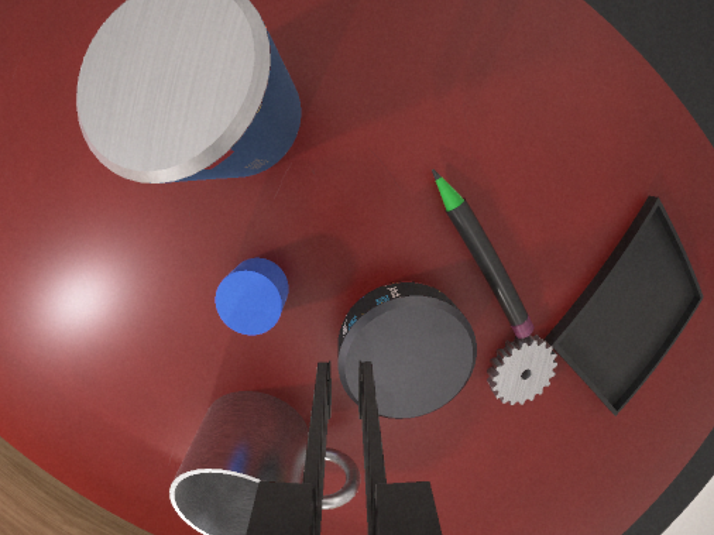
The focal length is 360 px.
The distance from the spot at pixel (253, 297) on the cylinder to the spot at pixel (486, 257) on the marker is 13.9 cm.
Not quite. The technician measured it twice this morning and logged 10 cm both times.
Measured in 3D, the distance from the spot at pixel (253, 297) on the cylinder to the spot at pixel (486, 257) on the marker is 10 cm.
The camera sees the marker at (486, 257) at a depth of 15.2 cm.
